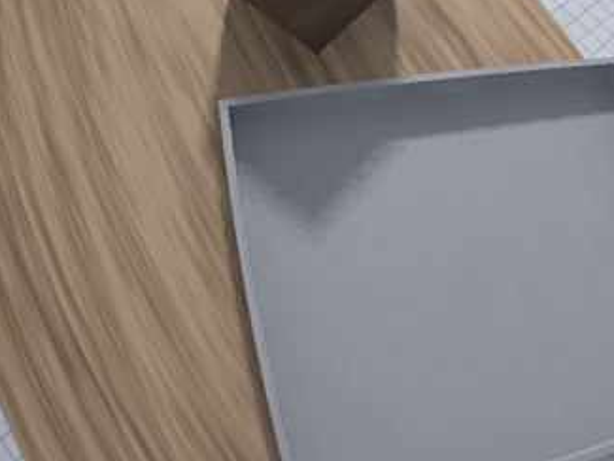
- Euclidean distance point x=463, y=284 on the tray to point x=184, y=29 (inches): 6.1
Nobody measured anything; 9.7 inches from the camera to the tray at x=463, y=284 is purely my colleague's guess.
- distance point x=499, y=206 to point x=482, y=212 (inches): 0.3
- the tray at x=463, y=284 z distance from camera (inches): 9.3
